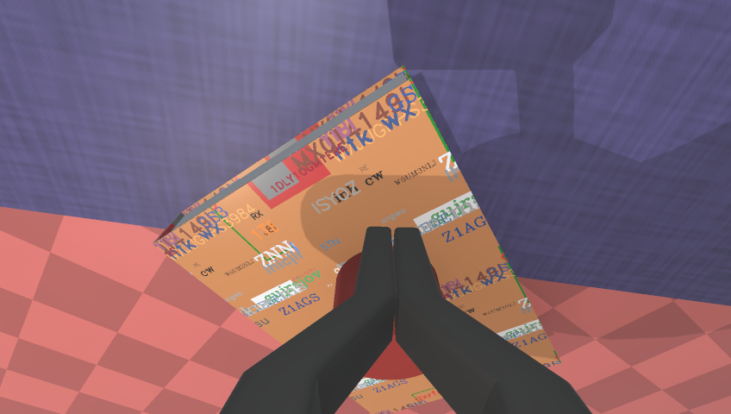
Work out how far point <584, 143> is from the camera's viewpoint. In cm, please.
13.5 centimeters
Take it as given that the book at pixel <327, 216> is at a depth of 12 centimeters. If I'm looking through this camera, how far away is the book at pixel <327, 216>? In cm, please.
12 centimeters
